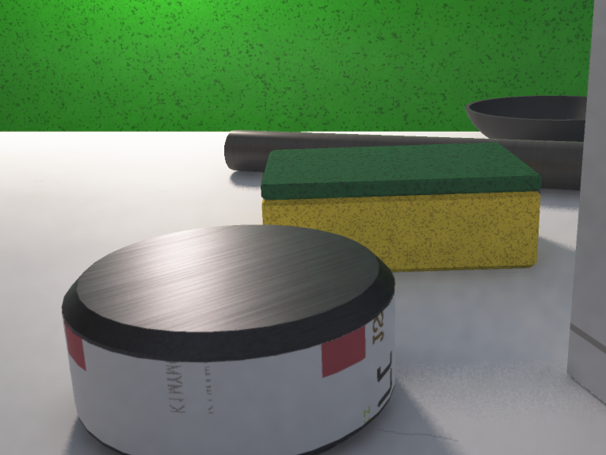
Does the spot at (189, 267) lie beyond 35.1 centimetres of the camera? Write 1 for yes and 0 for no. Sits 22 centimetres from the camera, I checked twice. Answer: 0
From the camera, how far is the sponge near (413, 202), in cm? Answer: 31 centimetres
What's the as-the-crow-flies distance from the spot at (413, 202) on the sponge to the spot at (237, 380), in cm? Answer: 15.5 centimetres
